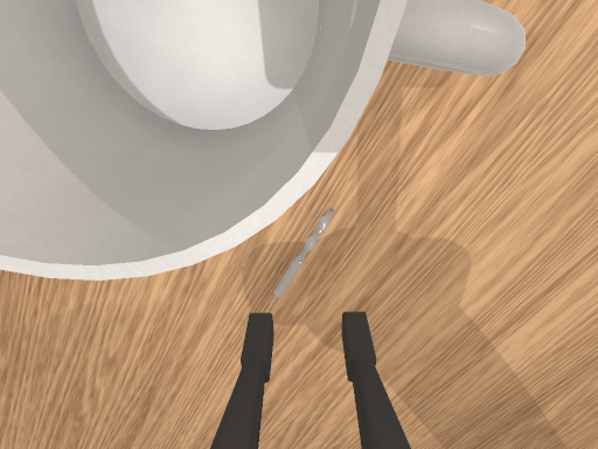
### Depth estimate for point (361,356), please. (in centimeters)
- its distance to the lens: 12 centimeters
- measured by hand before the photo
12 centimeters.

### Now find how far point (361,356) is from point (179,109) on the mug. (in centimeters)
Roughly 14 centimeters.

